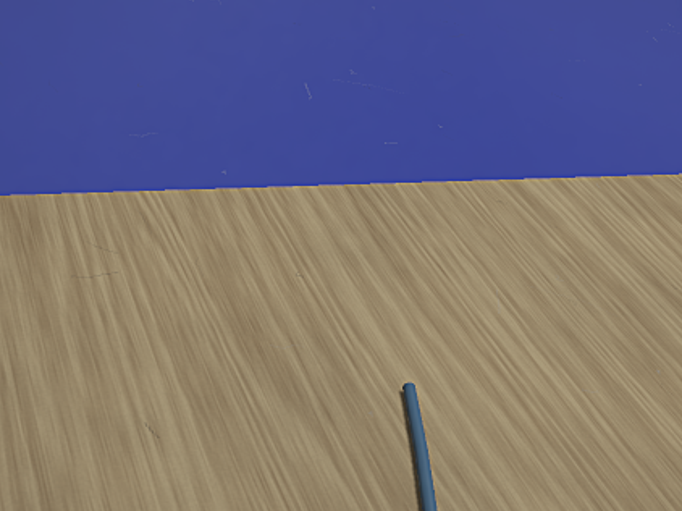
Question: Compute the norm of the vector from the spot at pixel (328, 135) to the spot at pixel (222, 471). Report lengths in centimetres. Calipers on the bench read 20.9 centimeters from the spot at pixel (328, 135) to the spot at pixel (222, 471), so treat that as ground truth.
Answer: 20.9 centimeters.

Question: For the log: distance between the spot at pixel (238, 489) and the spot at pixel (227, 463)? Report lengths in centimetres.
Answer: Approximately 0.9 centimeters.

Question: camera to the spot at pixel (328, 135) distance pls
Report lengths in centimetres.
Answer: Approximately 42.7 centimeters.

